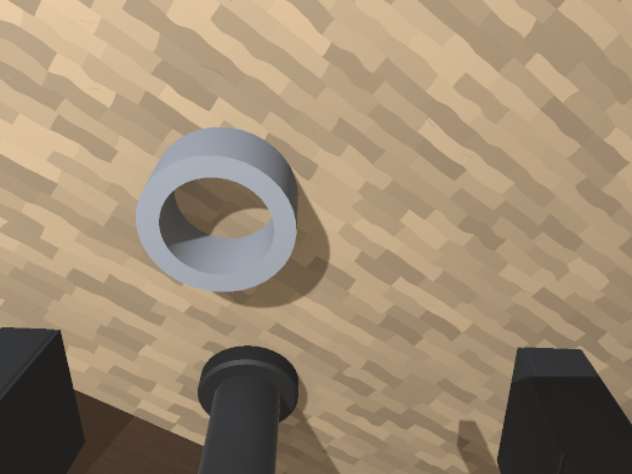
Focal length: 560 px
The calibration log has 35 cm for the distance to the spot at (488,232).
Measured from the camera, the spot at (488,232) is 35 cm away.
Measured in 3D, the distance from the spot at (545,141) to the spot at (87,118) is 25.5 cm.
